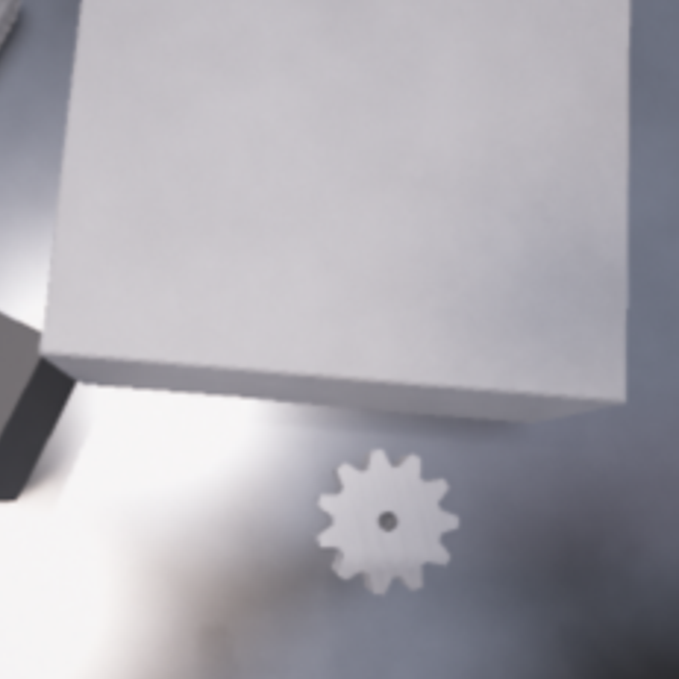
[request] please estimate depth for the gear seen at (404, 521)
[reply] 0.236 metres
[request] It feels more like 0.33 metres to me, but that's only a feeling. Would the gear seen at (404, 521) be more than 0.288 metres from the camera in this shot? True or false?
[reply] False
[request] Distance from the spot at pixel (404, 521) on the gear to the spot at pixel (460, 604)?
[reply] 0.037 metres
